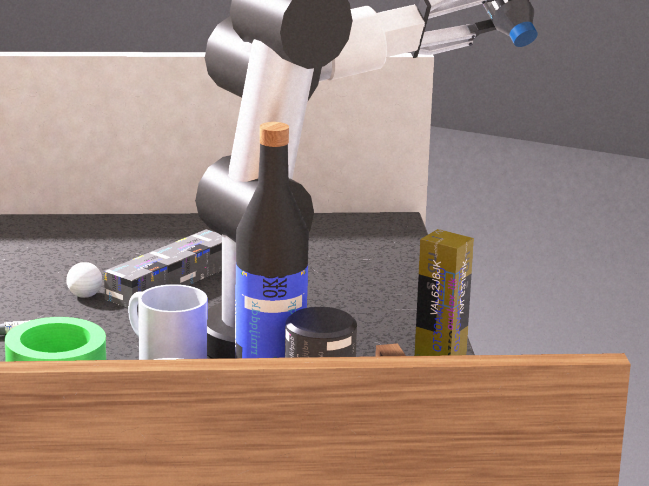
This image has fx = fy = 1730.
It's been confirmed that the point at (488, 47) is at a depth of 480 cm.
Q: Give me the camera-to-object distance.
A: The depth of the point at (488, 47) is 480 cm.
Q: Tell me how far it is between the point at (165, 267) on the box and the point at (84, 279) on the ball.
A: The segment joining the point at (165, 267) on the box and the point at (84, 279) on the ball has a length of 10 cm.
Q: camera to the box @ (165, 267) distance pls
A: The z-distance from the camera to the box @ (165, 267) is 209 cm.
